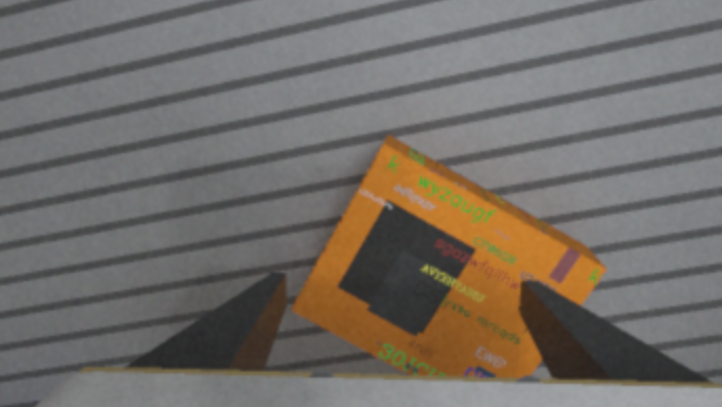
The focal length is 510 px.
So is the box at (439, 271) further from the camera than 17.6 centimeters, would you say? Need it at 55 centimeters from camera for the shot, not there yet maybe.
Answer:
yes
